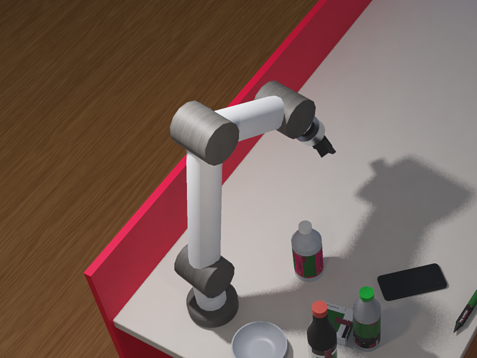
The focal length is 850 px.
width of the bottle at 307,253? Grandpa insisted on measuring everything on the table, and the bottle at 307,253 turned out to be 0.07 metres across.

0.07 metres wide.

